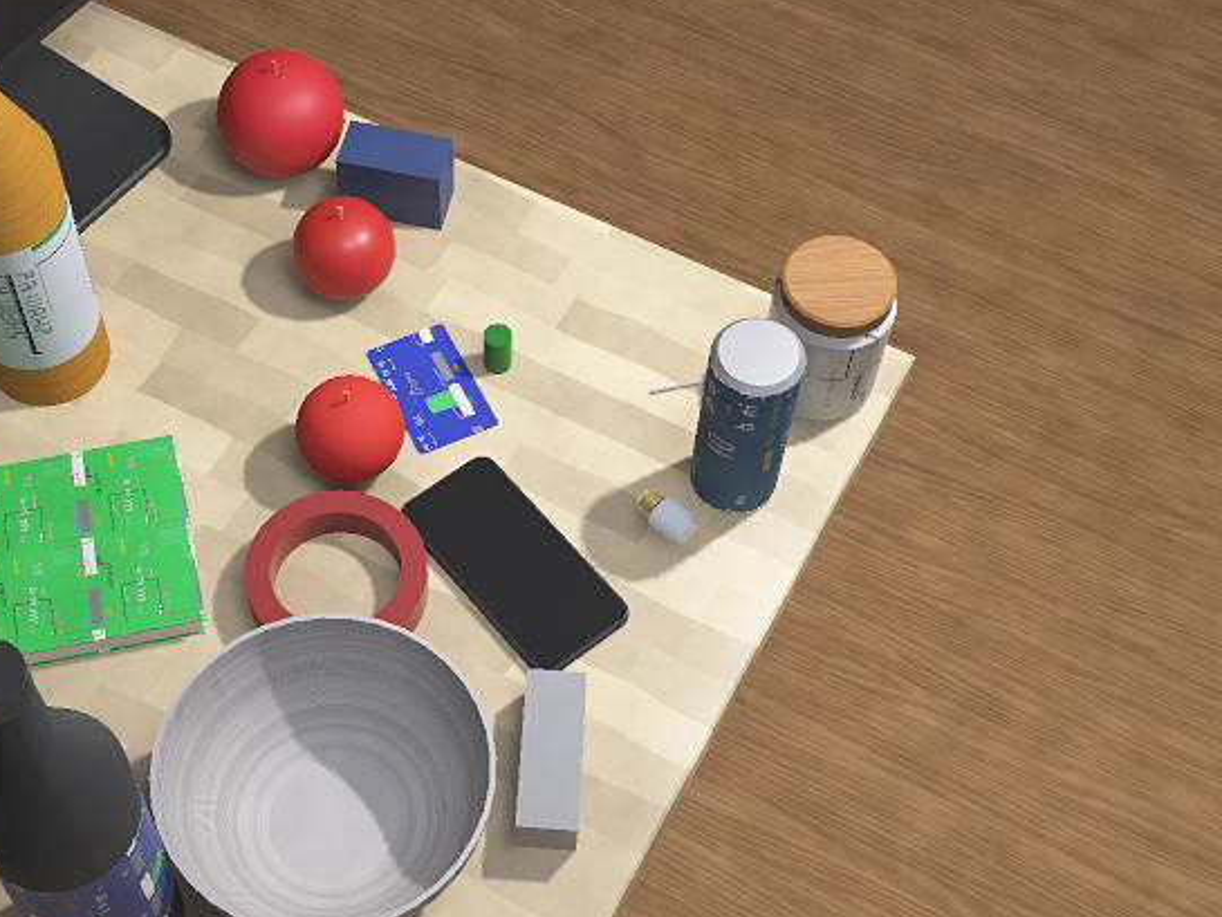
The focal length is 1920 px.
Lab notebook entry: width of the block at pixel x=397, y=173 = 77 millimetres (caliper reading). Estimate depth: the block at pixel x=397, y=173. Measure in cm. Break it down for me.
Actual span ≈ 7.7 cm (given)
Edges: (338, 163), (454, 186)
Span in the image = √((454 − 338)² + (186 − 163)²) = 118 px
Distance from the camera = focal length × actual span / span in the image = 1920 × 7.7 / 118 = 125.3 cm
